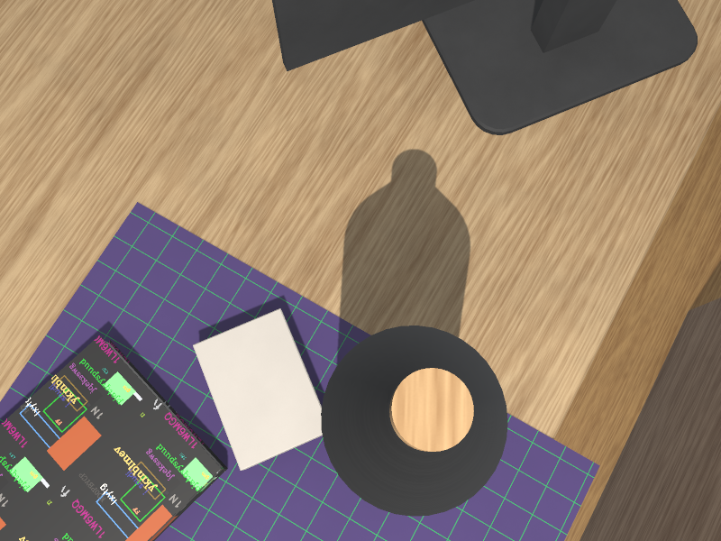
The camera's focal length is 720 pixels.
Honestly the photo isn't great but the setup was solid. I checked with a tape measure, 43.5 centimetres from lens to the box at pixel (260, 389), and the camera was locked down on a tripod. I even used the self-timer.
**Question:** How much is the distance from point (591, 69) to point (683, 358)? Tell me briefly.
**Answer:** I get 70.3 centimetres.

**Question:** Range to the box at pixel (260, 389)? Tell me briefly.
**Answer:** No need to estimate: it's 43.5 centimetres.

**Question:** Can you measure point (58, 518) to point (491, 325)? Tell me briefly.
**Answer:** I get 28.6 centimetres.

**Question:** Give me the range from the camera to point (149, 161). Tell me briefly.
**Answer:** The camera is 49.3 centimetres from point (149, 161).

